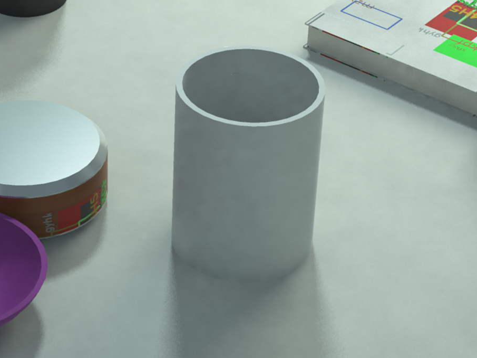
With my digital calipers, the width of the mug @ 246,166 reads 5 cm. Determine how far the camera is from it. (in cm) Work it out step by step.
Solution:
True size ≈ 5.0 cm (from the question)
Edge pixels: (173, 161), (318, 166)
Apparent size = sqrt((318 - 173)^2 + (166 - 161)^2) = 145 px
Focal length ≈ 1810 px
Depth = focal length * true size / apparent size = 1810 * 5.0 / 145 = 62.4 cm
